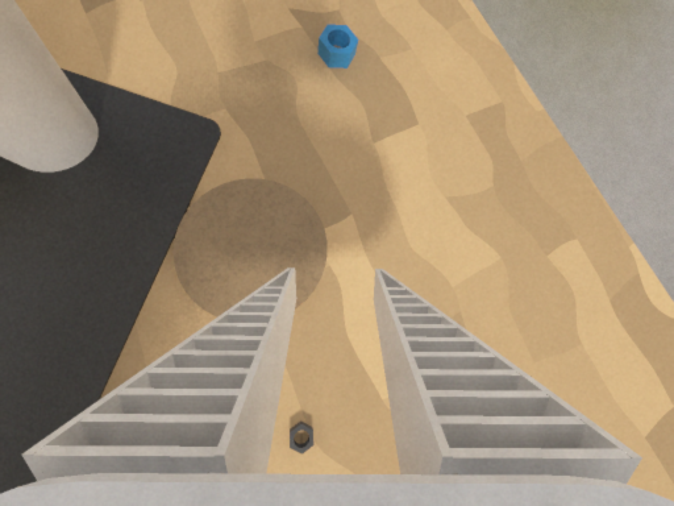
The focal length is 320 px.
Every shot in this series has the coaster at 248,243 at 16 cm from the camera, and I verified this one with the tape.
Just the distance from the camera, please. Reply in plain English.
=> It's 16 cm.
